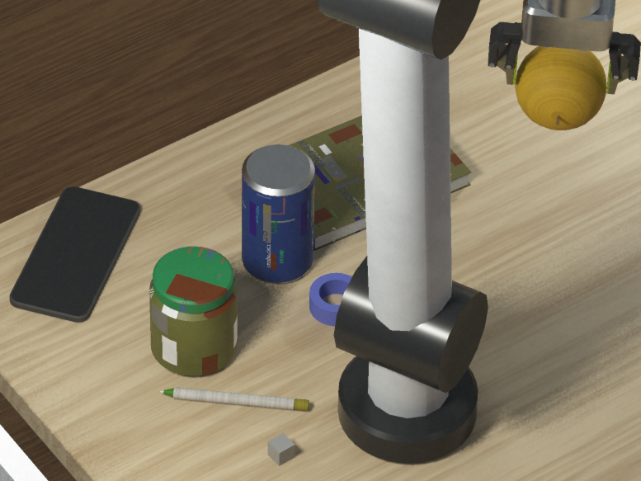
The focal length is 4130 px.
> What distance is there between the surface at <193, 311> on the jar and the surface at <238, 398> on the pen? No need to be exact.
~0.1 m
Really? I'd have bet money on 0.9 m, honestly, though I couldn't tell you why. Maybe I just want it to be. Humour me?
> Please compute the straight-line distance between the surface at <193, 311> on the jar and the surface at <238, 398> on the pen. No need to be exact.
~0.1 m
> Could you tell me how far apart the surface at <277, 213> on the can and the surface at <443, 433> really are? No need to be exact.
~0.3 m
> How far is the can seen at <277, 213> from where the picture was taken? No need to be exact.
~3.7 m
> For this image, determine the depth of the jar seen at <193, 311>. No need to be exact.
~3.7 m
